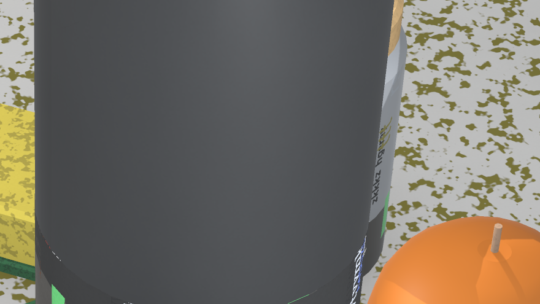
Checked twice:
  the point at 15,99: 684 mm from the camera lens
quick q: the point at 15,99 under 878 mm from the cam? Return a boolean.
true
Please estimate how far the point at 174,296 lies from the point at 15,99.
around 255 mm
